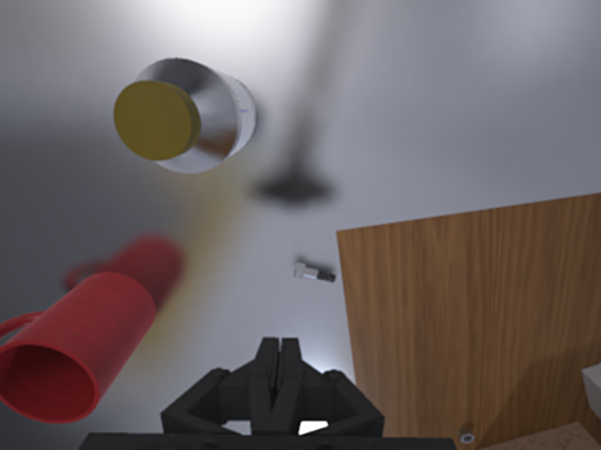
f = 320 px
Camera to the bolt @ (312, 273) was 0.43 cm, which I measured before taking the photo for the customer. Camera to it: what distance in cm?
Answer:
I think there's been a mix-up: it looks like 26.1 cm, not 0.43 cm.
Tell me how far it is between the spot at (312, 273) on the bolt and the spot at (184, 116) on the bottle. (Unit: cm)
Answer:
roughly 16.9 cm
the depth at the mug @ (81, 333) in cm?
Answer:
roughly 20.9 cm
